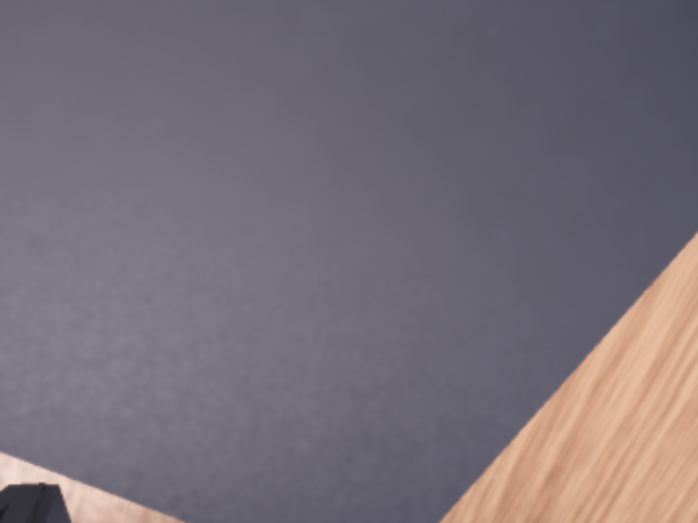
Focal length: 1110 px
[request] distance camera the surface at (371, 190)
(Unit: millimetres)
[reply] 291 mm or so.
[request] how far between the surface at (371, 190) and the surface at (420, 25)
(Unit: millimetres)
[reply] Just about 48 mm.
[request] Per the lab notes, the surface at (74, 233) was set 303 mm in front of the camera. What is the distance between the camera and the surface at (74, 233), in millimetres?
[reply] That's 303 mm.
